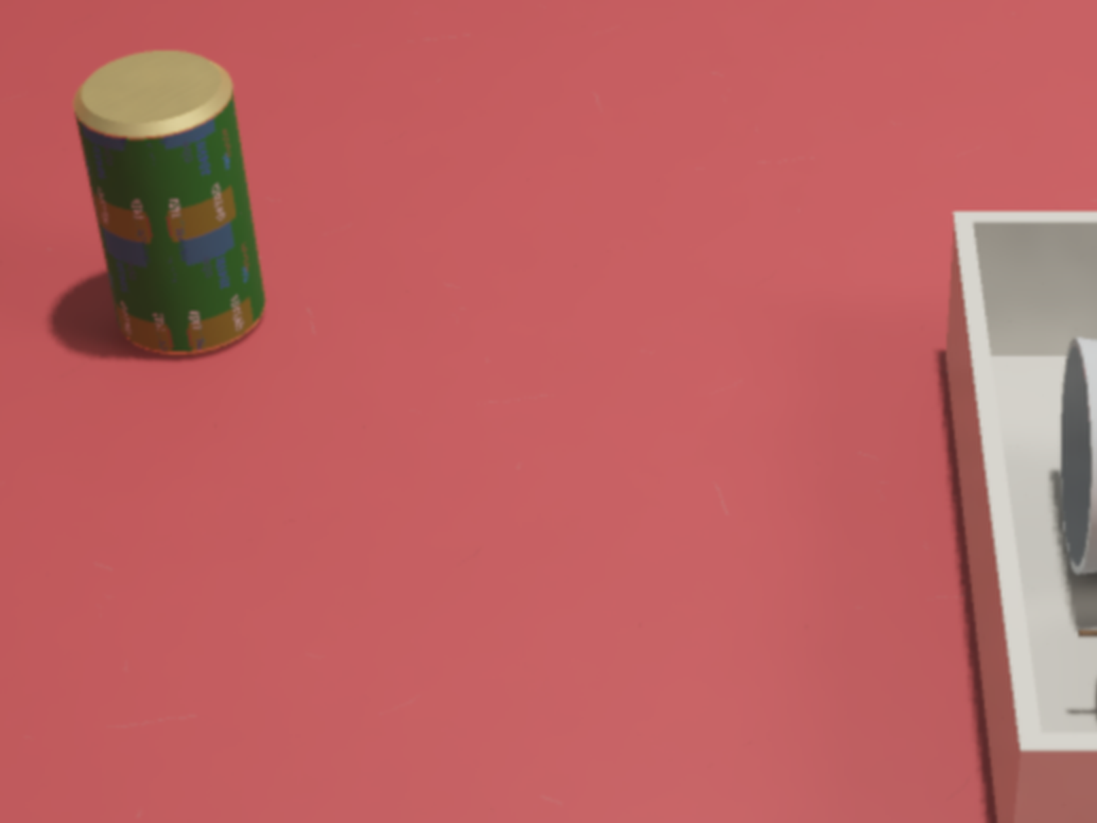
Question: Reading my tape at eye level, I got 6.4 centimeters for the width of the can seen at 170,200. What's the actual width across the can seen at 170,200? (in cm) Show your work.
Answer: Physical size = 6.4 cm, as given
No estimate is needed, so the answer is 6.4 cm.
